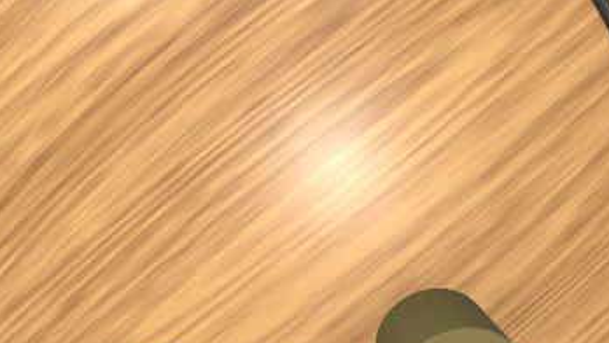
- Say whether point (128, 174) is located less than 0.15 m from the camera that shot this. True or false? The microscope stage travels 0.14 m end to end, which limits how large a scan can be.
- false
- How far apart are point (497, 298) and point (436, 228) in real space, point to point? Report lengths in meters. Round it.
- 0.04 m
